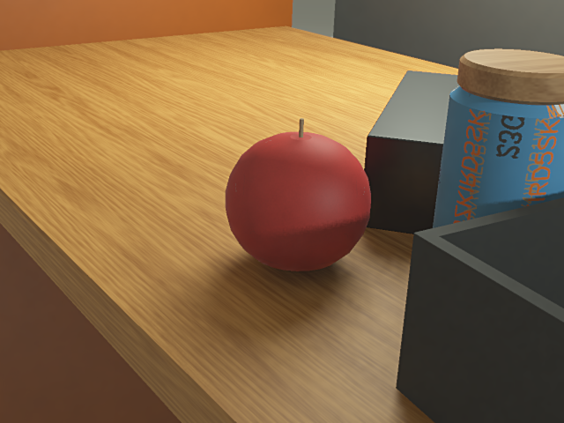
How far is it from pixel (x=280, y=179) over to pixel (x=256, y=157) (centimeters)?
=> 2.2
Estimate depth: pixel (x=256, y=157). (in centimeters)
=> 38.6
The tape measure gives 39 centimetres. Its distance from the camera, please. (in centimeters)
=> 39
